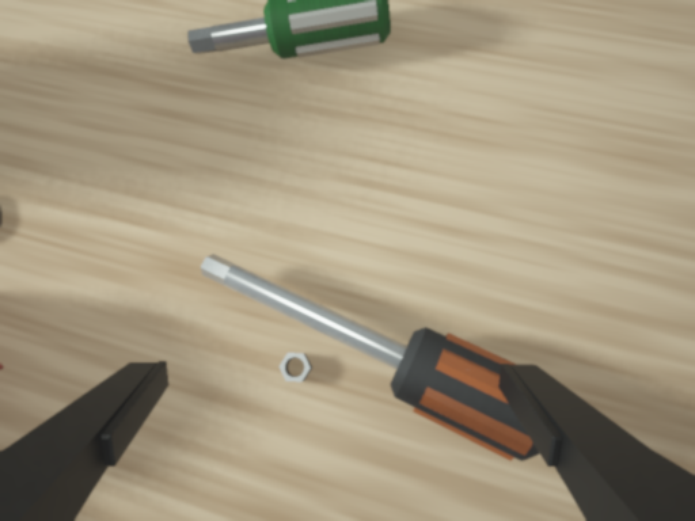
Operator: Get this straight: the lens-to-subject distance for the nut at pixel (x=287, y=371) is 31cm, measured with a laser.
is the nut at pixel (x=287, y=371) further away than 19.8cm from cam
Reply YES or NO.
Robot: YES
